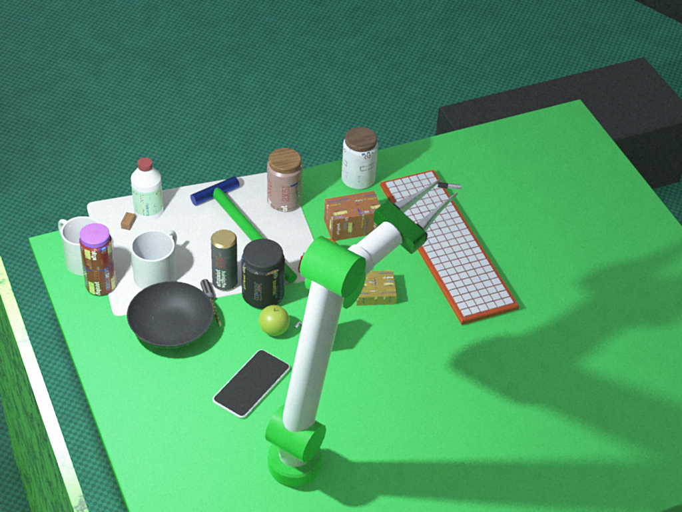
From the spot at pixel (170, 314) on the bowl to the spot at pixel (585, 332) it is 0.8 meters.
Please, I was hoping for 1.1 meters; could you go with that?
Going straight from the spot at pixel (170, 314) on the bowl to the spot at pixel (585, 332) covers 0.8 meters.
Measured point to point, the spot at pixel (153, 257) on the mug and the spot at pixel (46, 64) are 1.8 meters apart.
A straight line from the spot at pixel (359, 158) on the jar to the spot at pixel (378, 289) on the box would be 0.3 meters long.
